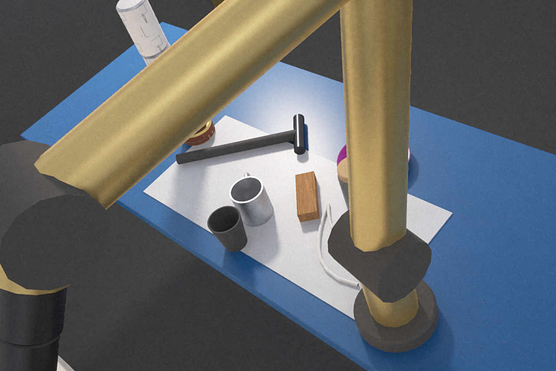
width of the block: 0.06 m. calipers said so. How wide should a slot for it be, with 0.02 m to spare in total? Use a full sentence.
Going by the figure you gave, it's 0.08 m.
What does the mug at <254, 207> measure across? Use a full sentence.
Edge to edge, the mug at <254, 207> spans 0.09 m.
